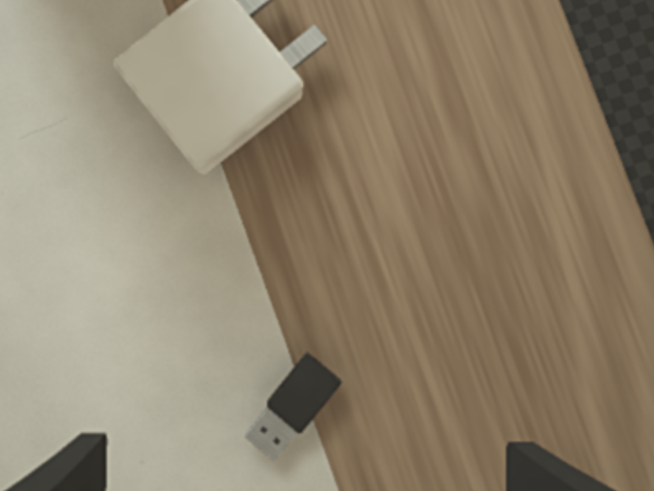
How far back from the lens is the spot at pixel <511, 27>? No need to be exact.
The depth is 0.21 meters.
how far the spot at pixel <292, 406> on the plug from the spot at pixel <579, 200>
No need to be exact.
My estimate is 0.11 meters.
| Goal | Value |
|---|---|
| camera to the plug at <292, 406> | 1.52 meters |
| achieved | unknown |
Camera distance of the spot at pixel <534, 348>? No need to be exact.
Around 0.21 meters.
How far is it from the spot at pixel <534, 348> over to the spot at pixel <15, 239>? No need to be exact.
Close to 0.17 meters.
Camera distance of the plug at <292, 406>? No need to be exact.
Its depth is about 0.2 meters.
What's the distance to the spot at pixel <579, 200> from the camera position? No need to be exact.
I'd say 0.21 meters.
